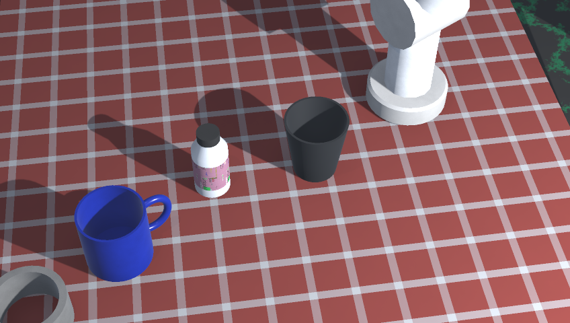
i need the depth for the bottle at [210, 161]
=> 1.14 m
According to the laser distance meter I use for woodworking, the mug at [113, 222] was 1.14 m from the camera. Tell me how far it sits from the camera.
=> 1.14 m
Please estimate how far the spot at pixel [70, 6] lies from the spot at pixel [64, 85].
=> 0.18 m
